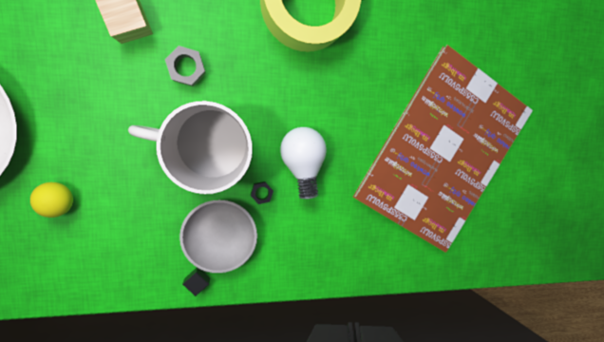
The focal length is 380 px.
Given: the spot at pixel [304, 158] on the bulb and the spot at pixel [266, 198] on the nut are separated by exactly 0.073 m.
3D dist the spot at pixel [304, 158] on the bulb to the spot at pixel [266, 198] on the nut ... 0.073 m
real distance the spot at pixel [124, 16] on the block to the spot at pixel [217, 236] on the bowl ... 0.242 m
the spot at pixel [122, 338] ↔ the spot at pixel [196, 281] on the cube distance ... 0.582 m
